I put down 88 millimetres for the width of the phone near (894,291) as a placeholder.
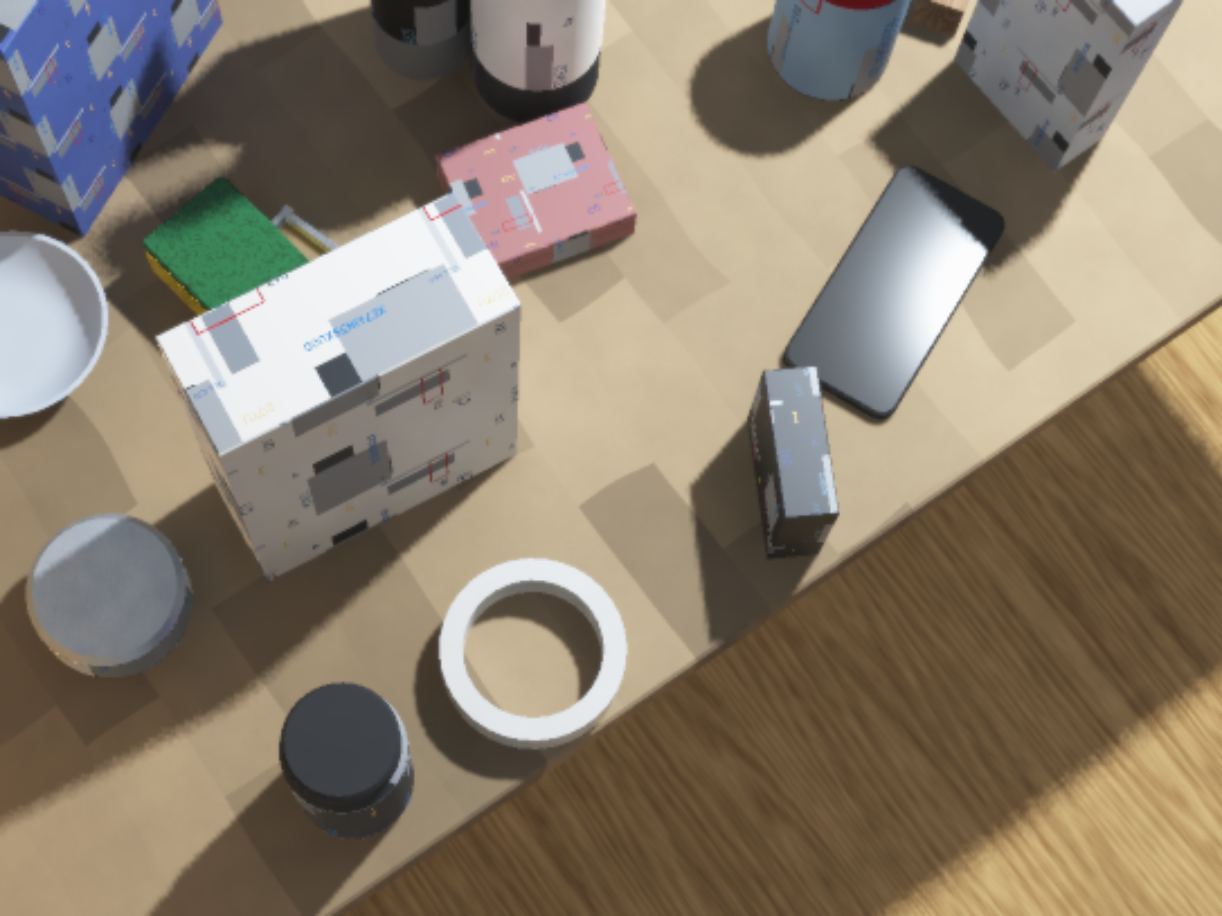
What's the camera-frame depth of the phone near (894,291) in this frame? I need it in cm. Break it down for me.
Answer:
Actual span ≈ 7.1 cm
Edge pixels: (842, 258), (947, 323)
Apparent span = sqrt((947 - 842)^2 + (323 - 258)^2) = 123 px
Focal length ≈ 2090 px
Depth = focal length * actual span / apparent span = 2090 * 7.1 / 123 = 120.6 cm
